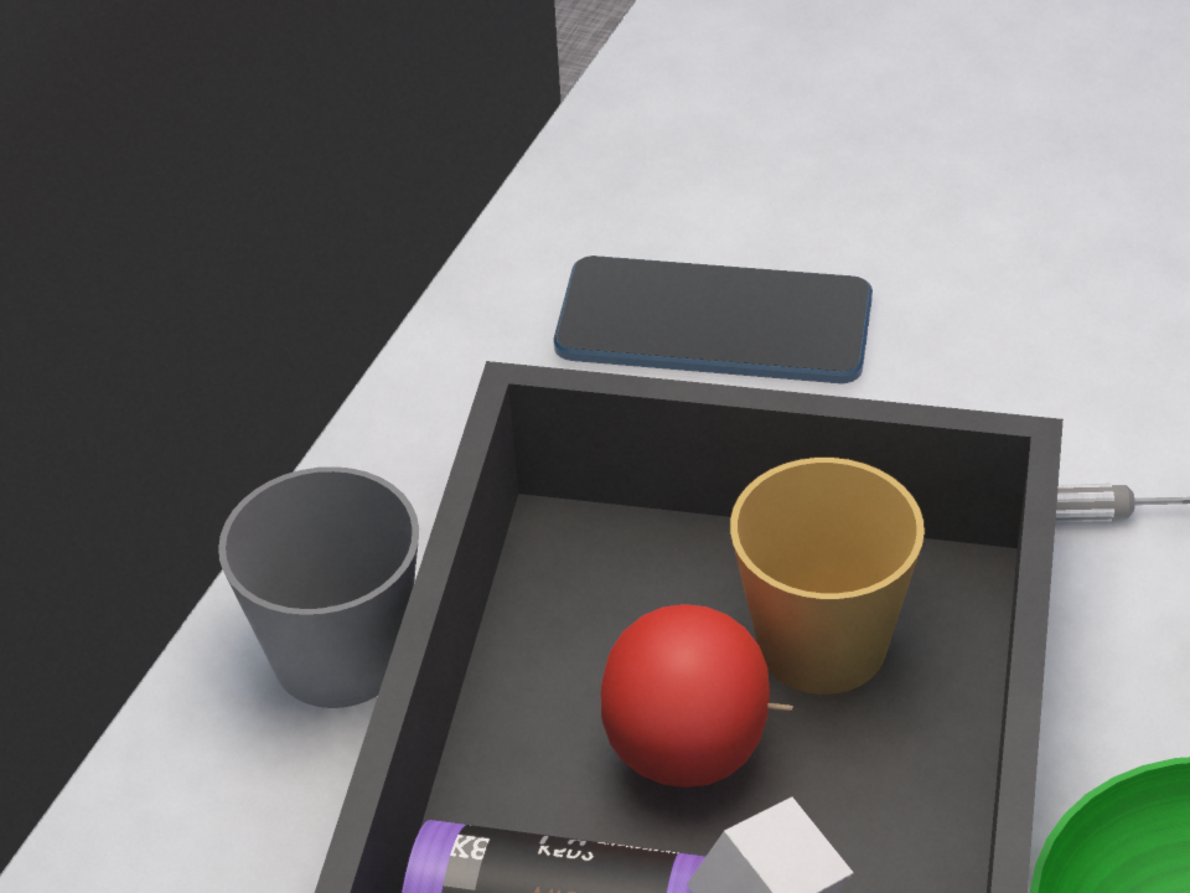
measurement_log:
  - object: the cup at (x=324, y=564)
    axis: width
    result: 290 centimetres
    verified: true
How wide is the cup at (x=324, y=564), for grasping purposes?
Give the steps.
290 centimetres can't be right, so I'll go by the picture.
Depth ≈ 101.0 cm
Opposite edges: (218, 549), (405, 609)
Span in pixels = √((405 - 218)² + (609 - 549)²) = 196 px
Focal length ≈ 2390 px
Physical span = depth · span in pixels / focal length = 101.0 · 196 / 2390 = 8.3 cm
